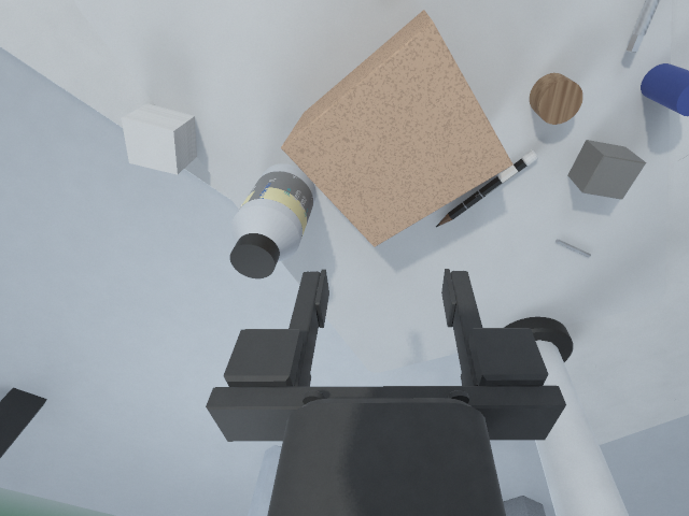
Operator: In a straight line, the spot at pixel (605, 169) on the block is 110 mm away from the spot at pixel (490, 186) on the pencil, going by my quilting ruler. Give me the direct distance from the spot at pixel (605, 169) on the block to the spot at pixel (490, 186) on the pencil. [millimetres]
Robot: 110 millimetres.
